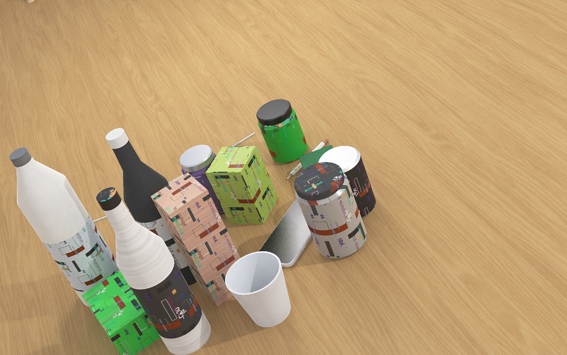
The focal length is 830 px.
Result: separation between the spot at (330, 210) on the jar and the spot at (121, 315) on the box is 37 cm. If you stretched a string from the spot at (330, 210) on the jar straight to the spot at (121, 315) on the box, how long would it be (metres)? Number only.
0.37
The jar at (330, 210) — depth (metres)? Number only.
1.29
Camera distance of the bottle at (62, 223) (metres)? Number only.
1.35
